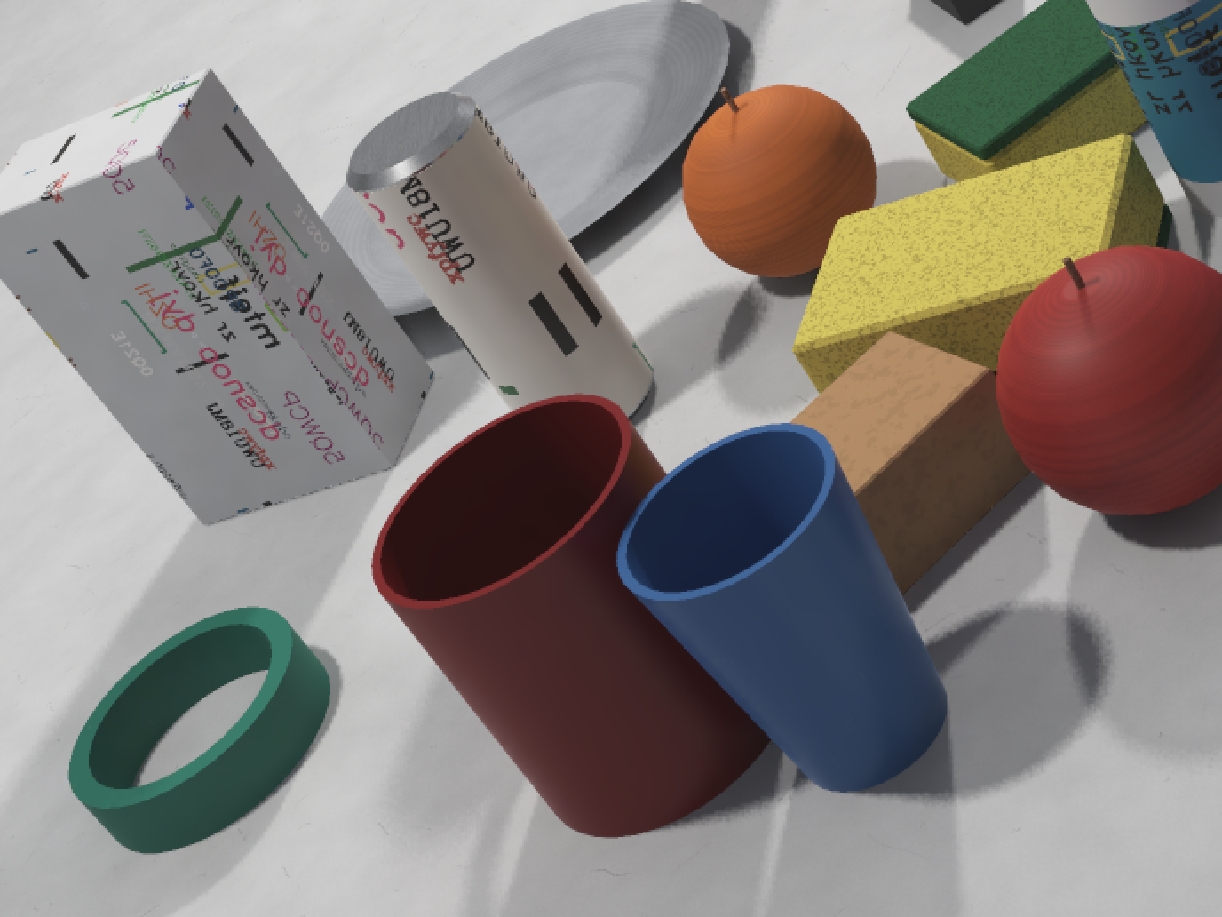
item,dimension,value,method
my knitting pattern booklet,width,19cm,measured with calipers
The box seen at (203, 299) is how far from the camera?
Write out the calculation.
Real span ≈ 11.2 cm
Endpoints: (93, 390), (322, 221)
Apparent span = sqrt((322 - 93)^2 + (390 - 221)^2) = 285 px
Focal length ≈ 2570 px
Distance from the camera = focal length * real span / apparent span = 2570 * 11.2 / 285 = 101.0 cm
